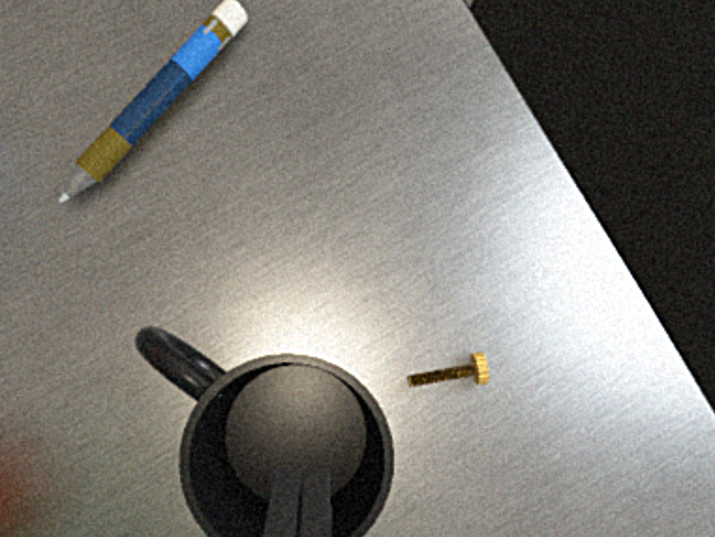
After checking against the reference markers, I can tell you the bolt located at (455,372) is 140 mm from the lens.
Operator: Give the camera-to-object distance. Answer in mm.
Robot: 140 mm
